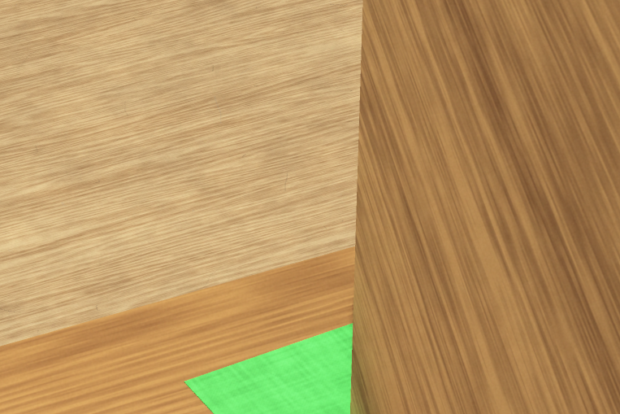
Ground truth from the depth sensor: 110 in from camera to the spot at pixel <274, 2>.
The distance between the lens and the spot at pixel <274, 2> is 110 in.
